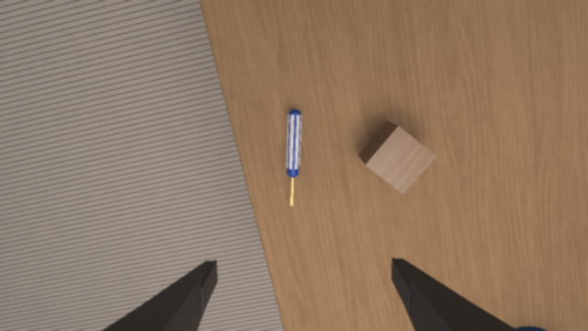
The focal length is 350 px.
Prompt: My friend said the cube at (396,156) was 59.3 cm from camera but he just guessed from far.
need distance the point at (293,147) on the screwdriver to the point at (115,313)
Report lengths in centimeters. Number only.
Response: 114.6

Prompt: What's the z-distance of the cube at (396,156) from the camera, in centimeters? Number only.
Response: 31.5

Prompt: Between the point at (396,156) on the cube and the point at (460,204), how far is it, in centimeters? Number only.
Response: 11.3

